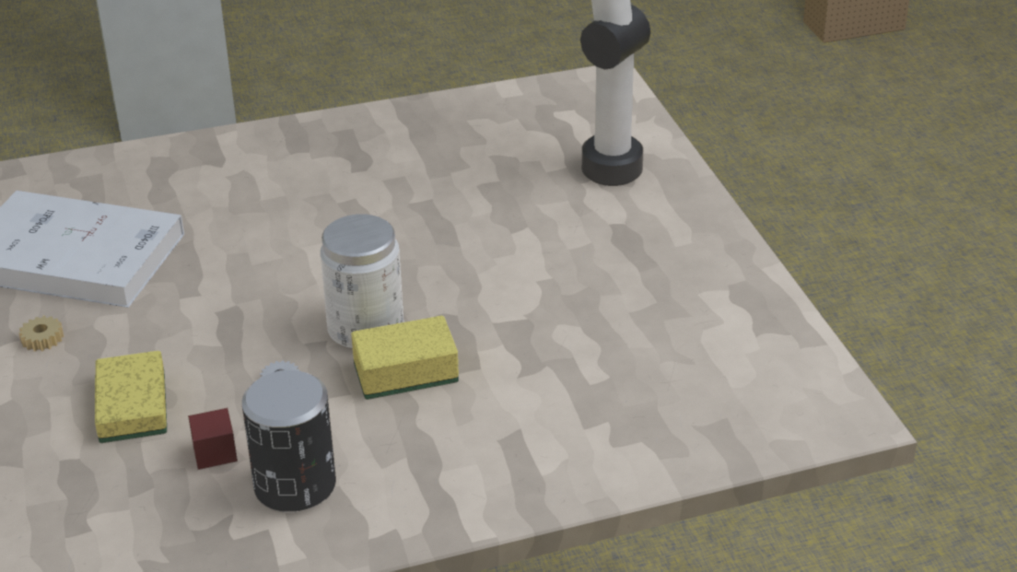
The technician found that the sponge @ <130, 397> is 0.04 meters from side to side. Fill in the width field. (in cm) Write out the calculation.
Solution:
Physical size ≈ 4.0 cm (your figure)
There's nothing to calculate: the width is 4.0 cm.
